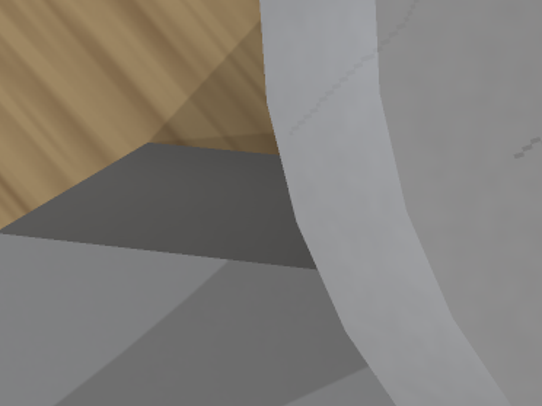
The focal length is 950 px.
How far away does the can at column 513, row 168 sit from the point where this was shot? 1.2 in
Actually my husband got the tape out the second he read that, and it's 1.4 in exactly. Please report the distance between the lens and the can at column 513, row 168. 1.4 in
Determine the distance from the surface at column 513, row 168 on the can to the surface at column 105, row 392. 3.5 in
